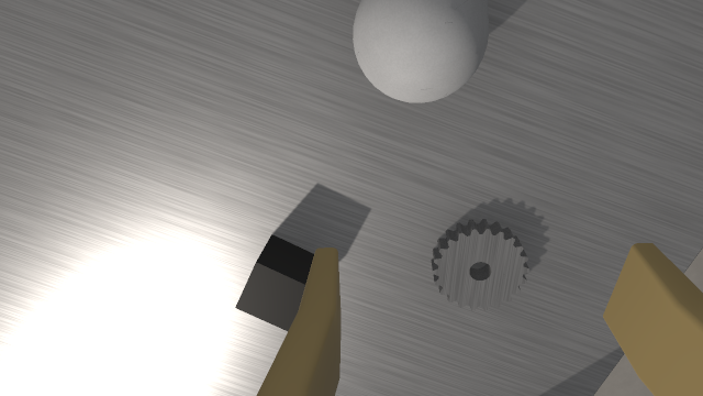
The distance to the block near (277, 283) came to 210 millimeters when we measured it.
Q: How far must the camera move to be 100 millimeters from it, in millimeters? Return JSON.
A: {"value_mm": 110}
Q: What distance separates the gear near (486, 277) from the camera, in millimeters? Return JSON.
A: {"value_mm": 219}
